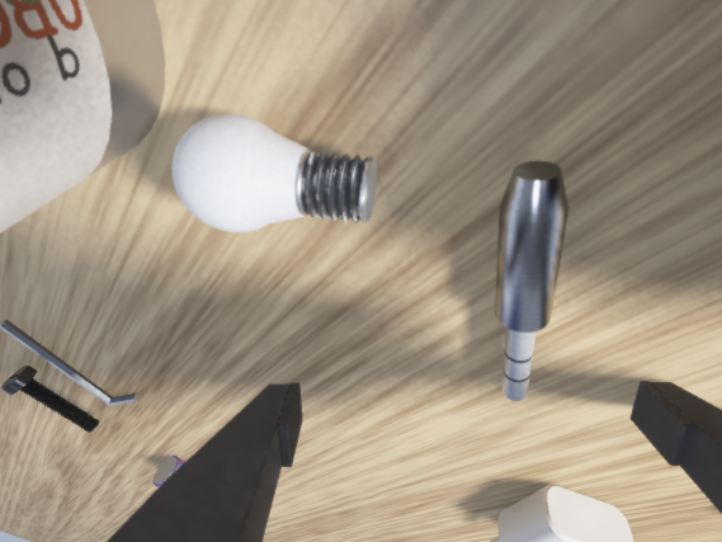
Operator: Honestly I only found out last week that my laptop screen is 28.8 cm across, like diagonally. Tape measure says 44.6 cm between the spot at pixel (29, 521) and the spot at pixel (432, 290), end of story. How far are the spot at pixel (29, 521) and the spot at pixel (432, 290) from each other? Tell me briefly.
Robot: Straight line: 44.6 cm.
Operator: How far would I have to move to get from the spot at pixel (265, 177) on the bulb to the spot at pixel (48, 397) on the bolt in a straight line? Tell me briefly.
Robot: Straight line: 15.4 cm.
